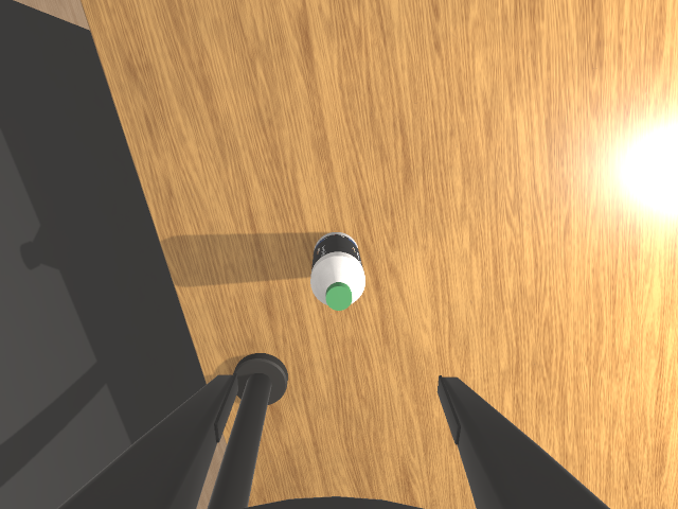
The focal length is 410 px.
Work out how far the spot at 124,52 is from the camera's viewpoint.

53.8 cm.

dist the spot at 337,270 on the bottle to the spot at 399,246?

16.9 cm.

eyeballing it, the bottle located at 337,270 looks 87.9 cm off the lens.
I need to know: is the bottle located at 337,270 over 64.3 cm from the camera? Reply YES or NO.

NO.

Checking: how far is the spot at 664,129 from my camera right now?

58.5 cm.

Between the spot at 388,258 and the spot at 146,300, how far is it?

71 cm.

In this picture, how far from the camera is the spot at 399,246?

62.7 cm.

